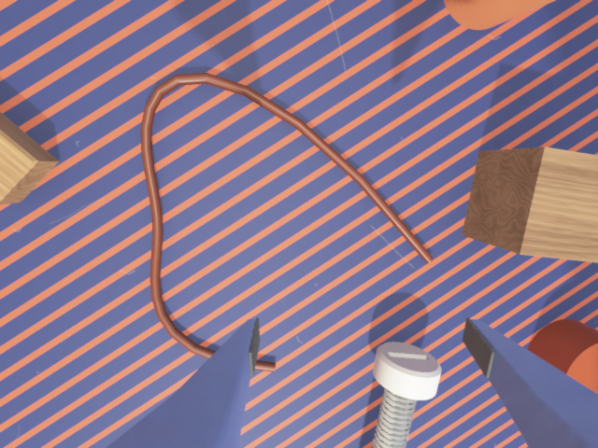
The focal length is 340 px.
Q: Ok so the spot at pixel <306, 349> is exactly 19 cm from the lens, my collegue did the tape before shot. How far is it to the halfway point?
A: 9.5 cm.
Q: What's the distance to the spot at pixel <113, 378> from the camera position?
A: 17.8 cm.
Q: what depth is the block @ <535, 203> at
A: 14.6 cm.
